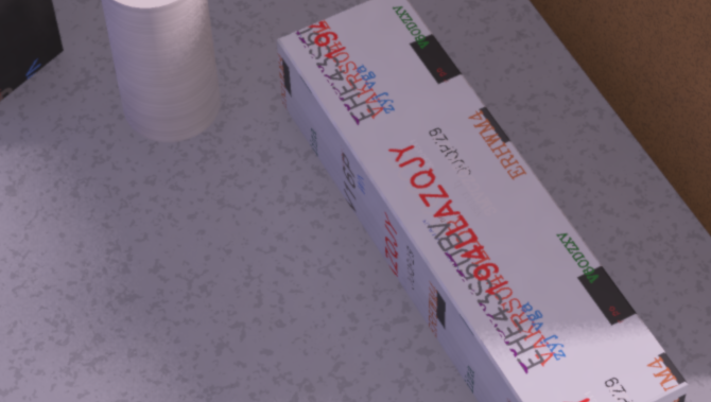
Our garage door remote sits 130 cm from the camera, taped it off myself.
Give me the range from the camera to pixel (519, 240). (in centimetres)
62
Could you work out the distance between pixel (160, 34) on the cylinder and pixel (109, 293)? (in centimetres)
8.7
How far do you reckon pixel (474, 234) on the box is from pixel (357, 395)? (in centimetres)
6.3
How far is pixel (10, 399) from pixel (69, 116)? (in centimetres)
11.3
